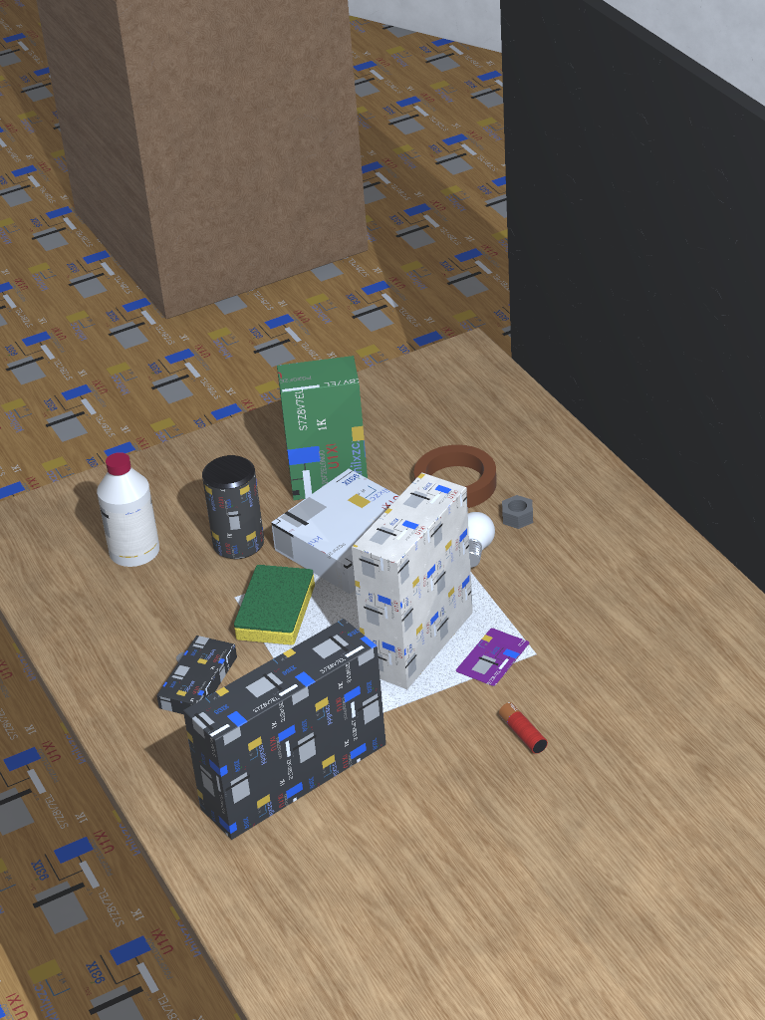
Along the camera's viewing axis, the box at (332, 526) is 2.57 m out.
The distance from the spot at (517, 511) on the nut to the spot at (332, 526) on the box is 0.25 m.
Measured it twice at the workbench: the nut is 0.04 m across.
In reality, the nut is 0.04 m wide.
